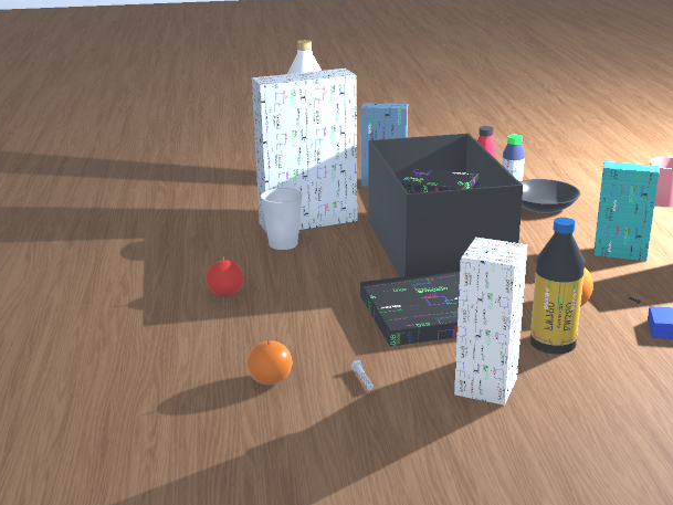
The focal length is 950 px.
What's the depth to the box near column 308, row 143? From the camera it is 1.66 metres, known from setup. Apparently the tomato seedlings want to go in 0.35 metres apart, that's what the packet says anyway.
1.66 metres
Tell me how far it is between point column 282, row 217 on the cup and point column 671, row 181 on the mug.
0.74 metres
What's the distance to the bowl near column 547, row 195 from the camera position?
1.84 metres
